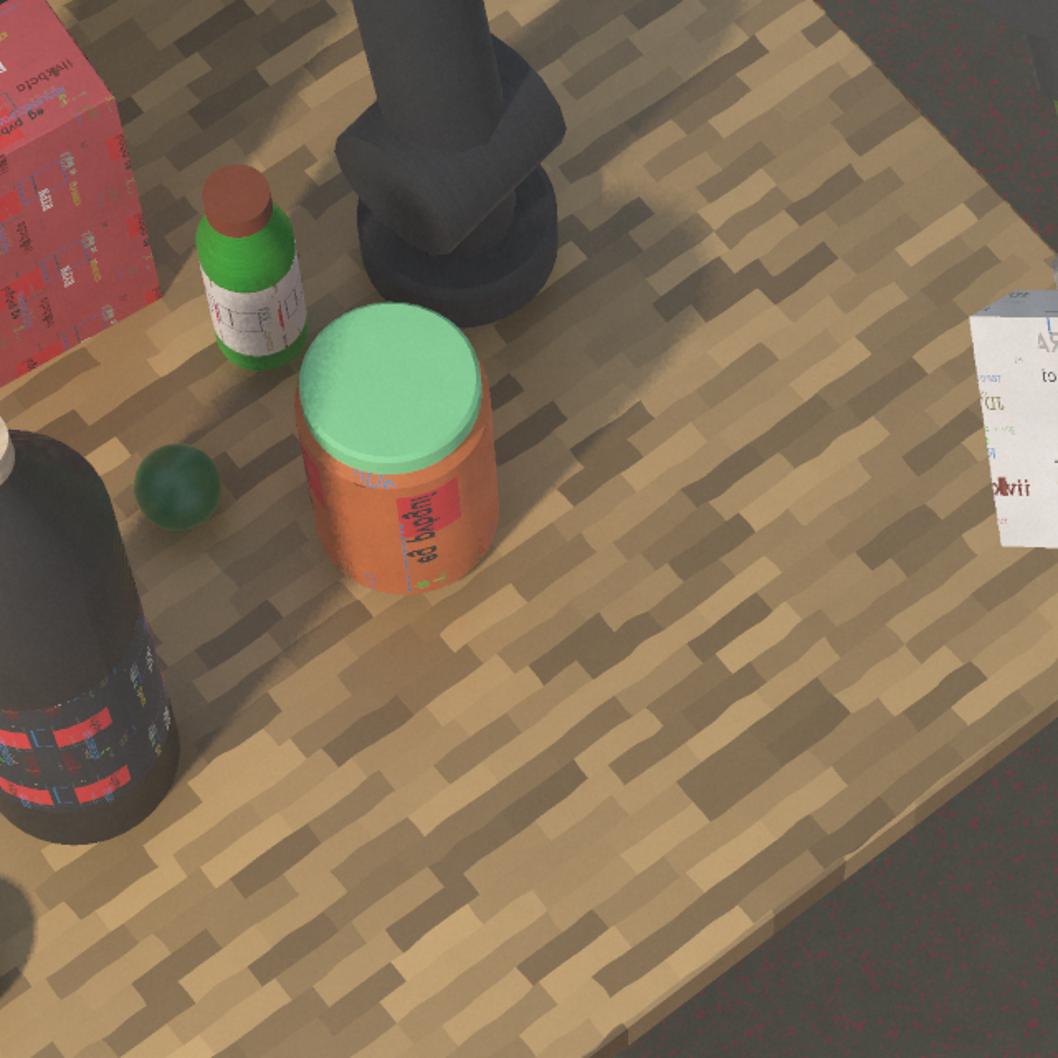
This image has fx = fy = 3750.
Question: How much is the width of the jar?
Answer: 0.08 metres.

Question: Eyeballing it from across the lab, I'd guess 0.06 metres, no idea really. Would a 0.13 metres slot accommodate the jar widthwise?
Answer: Yes.

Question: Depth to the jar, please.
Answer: 1.59 metres.

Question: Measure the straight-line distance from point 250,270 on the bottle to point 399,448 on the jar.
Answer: 0.14 metres.

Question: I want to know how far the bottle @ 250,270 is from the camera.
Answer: 1.67 metres.

